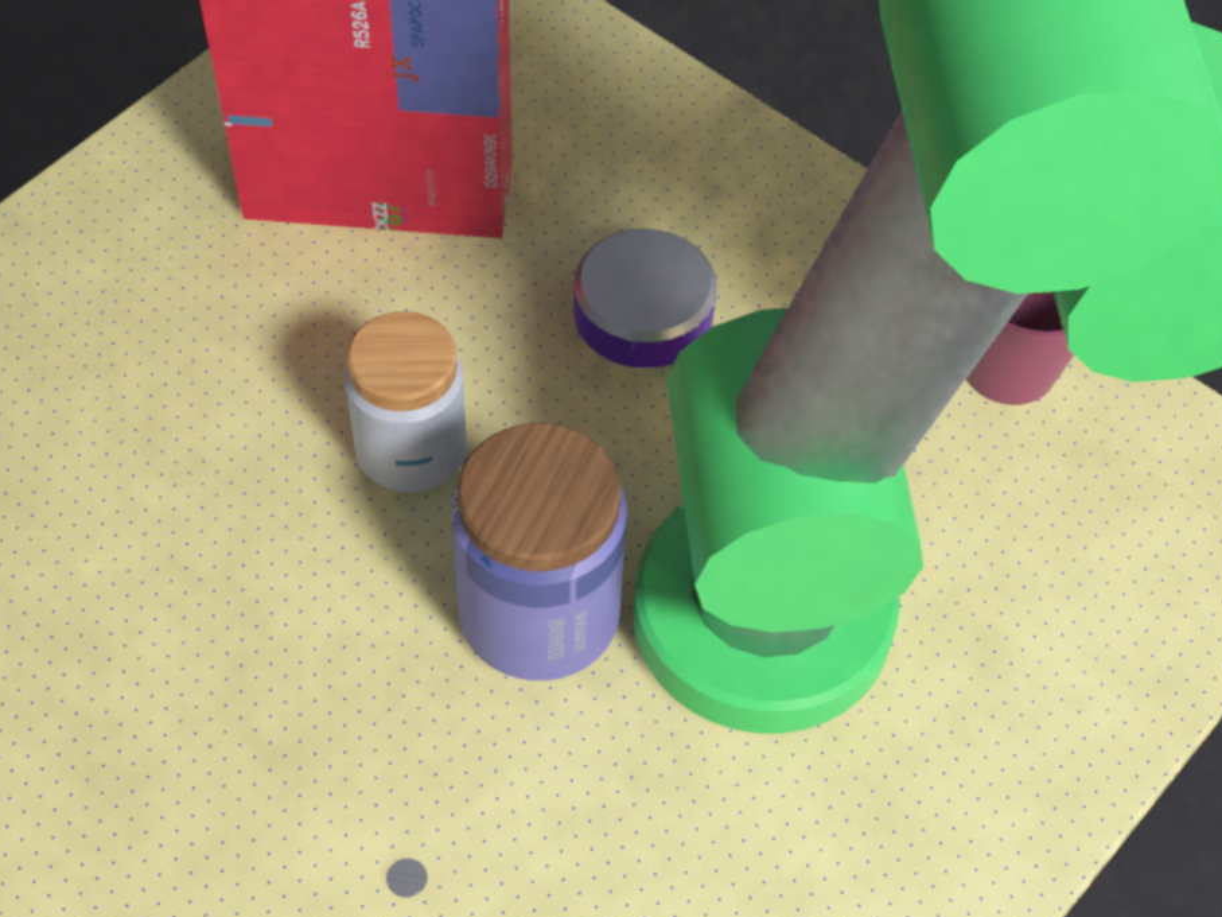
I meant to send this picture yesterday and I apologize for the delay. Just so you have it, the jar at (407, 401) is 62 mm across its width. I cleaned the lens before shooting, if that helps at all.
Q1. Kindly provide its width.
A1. 62 mm

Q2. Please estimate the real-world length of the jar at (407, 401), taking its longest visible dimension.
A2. approx. 104 mm

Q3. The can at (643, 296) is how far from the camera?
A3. approx. 1167 mm

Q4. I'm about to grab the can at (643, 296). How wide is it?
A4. approx. 83 mm

